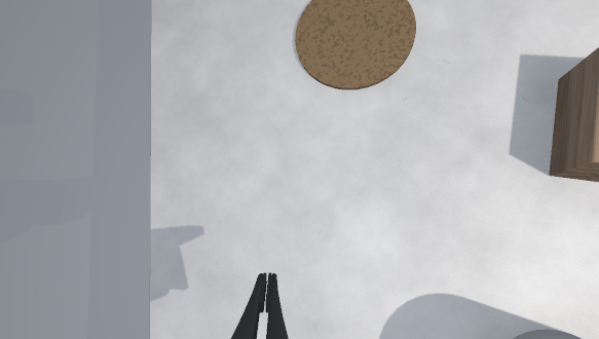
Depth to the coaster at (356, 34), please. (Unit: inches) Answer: Approximately 11.3 inches
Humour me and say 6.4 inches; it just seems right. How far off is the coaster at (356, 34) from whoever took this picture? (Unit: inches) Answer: Approximately 11.3 inches
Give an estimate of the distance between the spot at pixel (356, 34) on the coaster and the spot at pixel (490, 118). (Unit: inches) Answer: Approximately 5.1 inches
